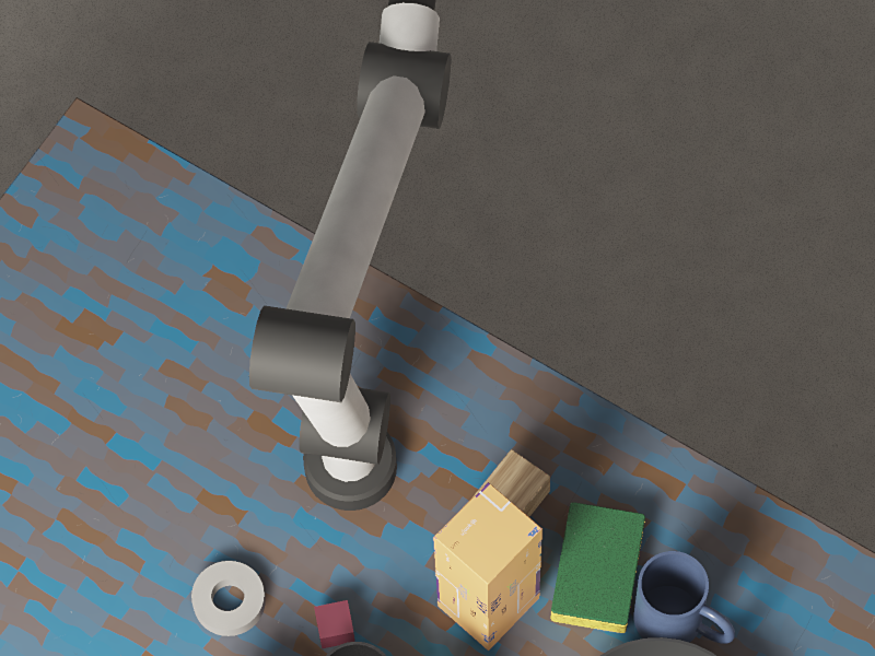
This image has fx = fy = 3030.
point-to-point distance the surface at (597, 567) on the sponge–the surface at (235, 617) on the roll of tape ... 0.35 meters
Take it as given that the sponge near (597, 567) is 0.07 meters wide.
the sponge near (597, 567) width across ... 0.07 meters
